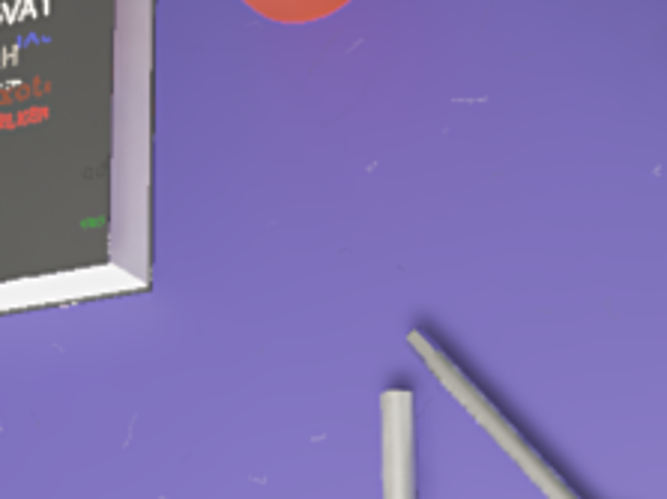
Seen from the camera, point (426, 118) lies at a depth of 44 cm.
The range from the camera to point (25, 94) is 46 cm.
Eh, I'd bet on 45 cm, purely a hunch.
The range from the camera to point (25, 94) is 46 cm.
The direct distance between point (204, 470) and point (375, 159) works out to 11 cm.
